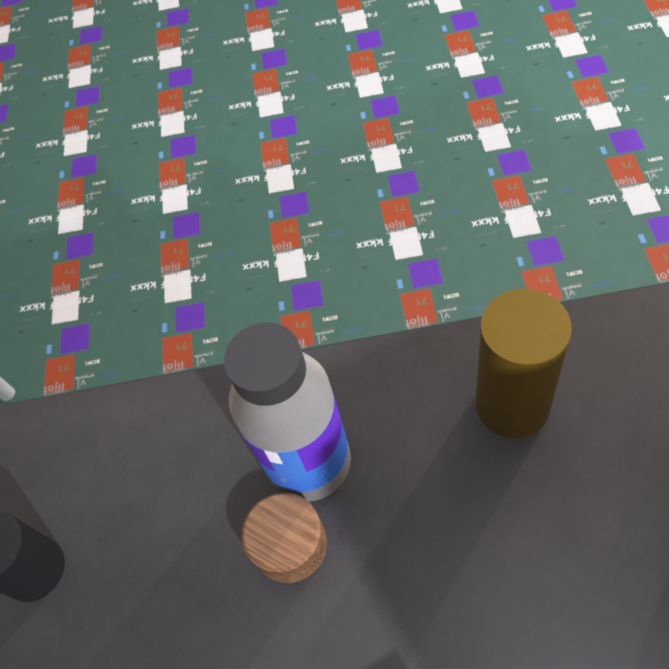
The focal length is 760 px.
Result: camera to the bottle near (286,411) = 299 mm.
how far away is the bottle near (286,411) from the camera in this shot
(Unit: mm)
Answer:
299 mm.
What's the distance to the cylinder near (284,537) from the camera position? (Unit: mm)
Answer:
341 mm.
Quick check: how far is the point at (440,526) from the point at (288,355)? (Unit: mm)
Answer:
128 mm.
